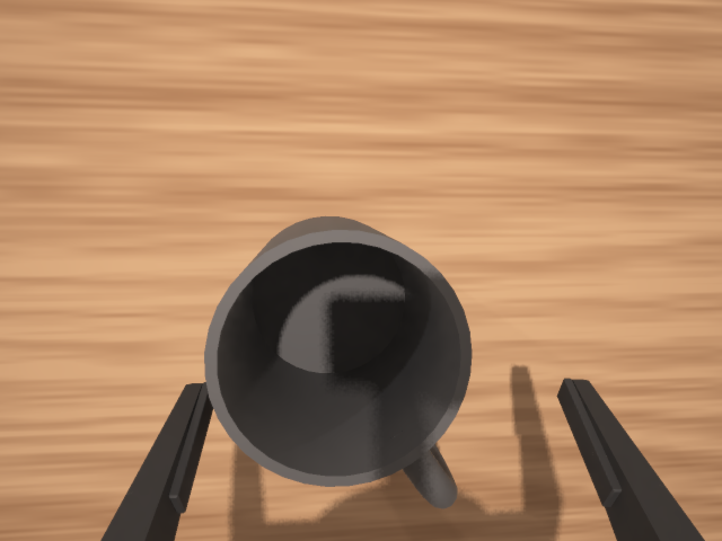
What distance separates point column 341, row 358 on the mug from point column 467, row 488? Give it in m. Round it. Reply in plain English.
A string stretched from point column 341, row 358 on the mug to point column 467, row 488 would measure 0.09 metres.
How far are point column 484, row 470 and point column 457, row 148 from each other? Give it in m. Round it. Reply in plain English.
The direct distance between point column 484, row 470 and point column 457, row 148 works out to 0.14 metres.
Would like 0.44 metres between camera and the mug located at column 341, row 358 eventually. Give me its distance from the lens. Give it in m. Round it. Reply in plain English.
The mug located at column 341, row 358 has a depth from the camera of 0.2 metres.
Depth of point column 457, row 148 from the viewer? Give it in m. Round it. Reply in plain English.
The camera sees point column 457, row 148 at a depth of 0.19 metres.
